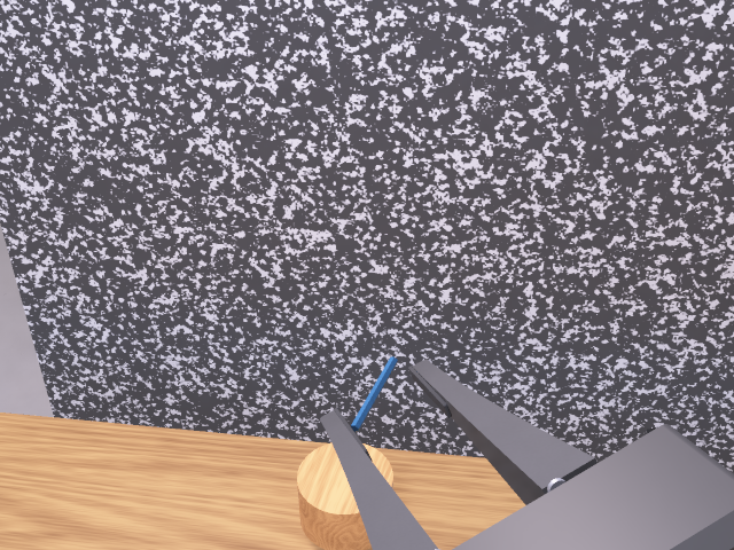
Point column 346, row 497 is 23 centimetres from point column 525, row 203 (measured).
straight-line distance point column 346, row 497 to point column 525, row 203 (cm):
23
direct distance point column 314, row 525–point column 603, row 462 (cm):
40.2
